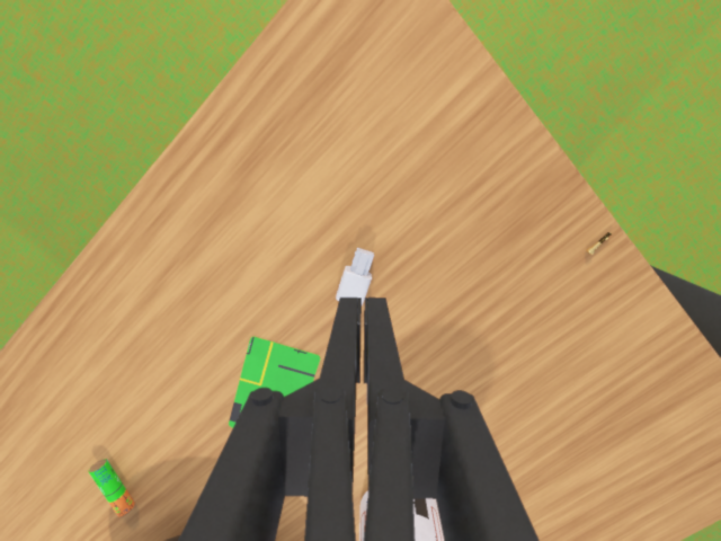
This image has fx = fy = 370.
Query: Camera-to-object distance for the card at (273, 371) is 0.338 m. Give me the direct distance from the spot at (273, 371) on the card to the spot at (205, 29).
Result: 1.088 m
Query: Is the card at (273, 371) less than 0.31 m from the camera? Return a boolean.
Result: False
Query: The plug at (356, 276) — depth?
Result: It's 0.291 m away.
